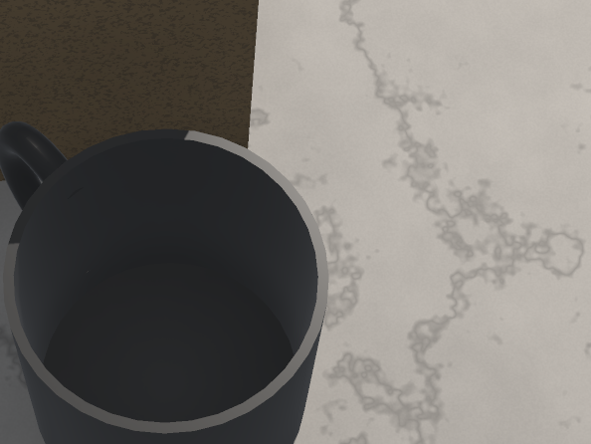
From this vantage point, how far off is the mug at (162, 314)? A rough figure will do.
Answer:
roughly 59 centimetres
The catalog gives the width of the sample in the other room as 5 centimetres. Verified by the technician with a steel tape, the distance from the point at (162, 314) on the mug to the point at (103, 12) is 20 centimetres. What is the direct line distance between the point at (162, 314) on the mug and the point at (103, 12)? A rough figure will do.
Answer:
20 centimetres
